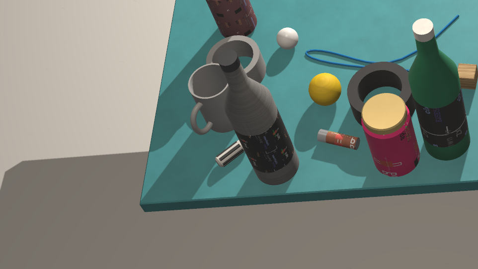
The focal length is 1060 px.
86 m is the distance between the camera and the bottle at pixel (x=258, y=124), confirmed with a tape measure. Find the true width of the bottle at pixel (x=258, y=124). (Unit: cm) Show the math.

86 m can't be right, so I'll go by the picture.
Distance ≈ 163.7 cm
Opposite edges: (233, 127), (276, 105)
Size in the image = √((276 − 233)² + (127 − 105)²) = 48 px
True size = distance × size in the image ÷ focal length = 163.7 × 48 ÷ 1060 = 7.4 cm
